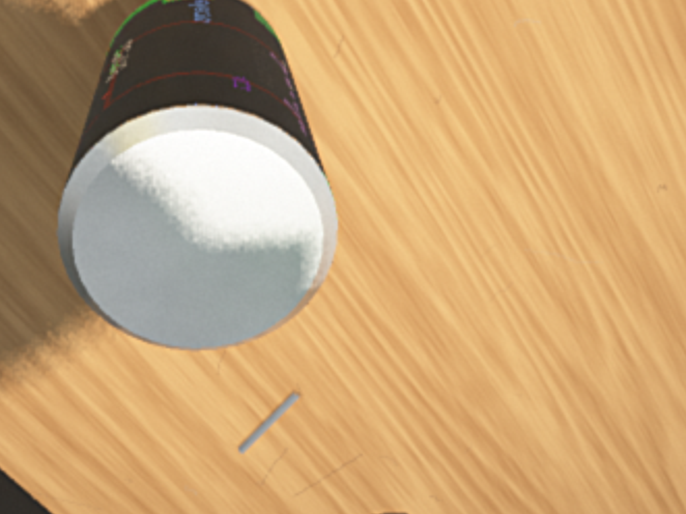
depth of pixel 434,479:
16.2 inches
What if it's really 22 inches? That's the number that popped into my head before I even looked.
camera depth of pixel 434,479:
16.2 inches
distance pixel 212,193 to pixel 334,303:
6.9 inches
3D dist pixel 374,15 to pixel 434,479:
9.1 inches
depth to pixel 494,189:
13.1 inches
